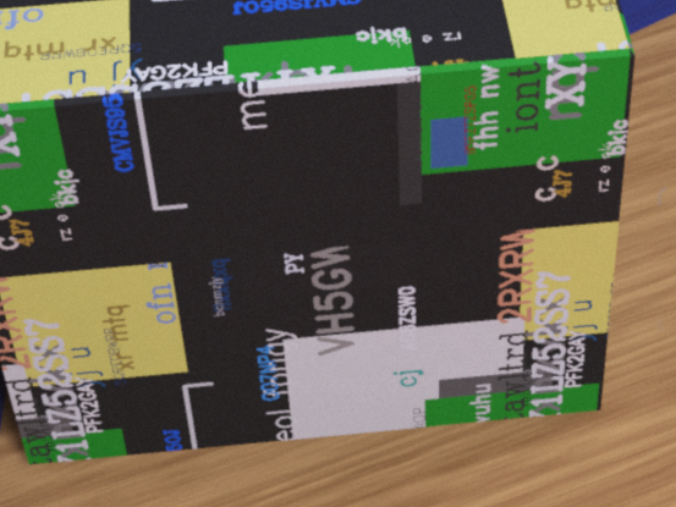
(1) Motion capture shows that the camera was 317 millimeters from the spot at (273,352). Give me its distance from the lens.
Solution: 317 millimeters
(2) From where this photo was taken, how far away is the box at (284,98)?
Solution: 274 millimeters
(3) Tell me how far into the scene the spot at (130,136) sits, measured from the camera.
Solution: 277 millimeters
